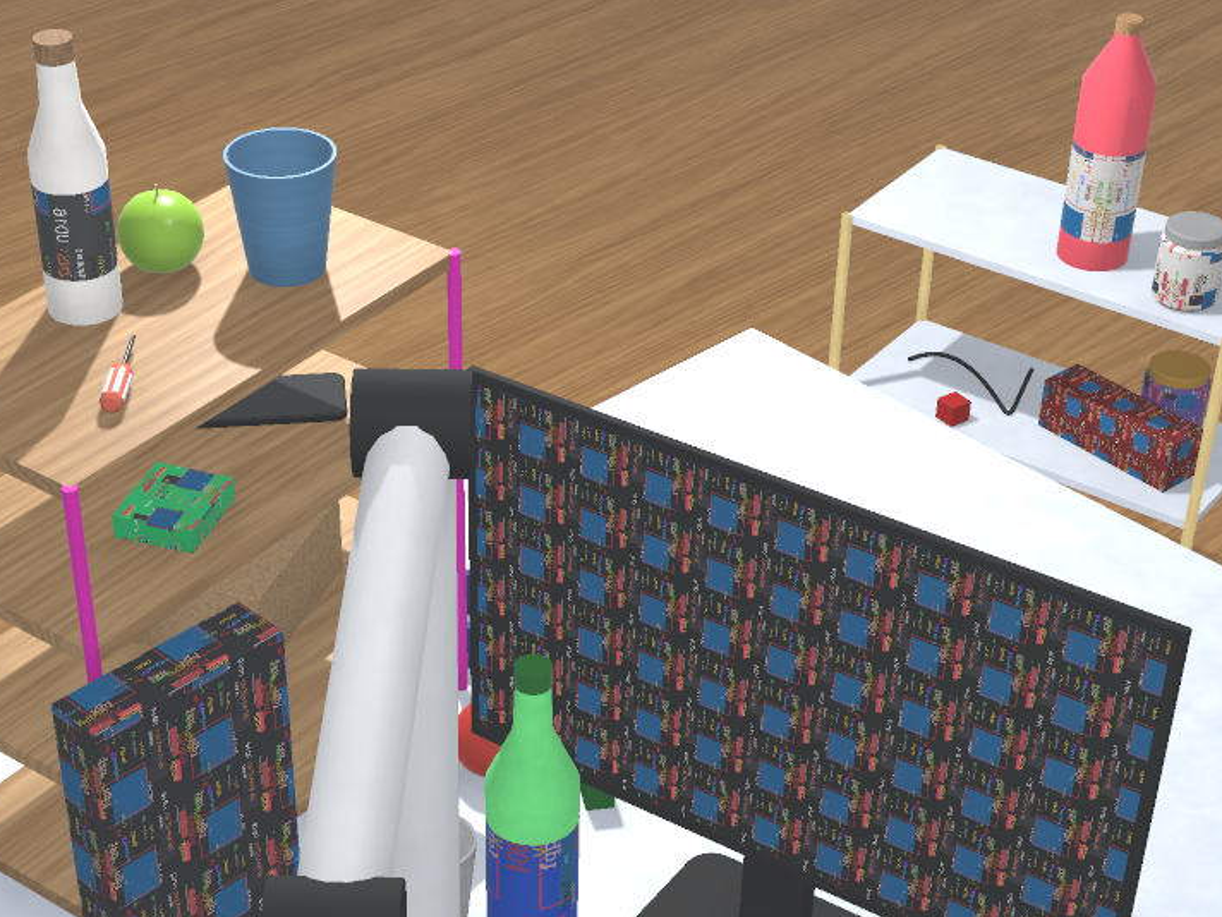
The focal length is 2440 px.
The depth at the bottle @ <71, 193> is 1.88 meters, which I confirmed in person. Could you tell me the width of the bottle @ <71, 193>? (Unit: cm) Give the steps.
Depth ≈ 188.0 cm, as given
Opposite edges: (32, 181), (107, 172)
Size in pixels = √((107 - 32)² + (181 - 172)²) = 76 px
Real size = depth × size in pixels / focal length = 188.0 × 76 / 2440 = 5.9 cm
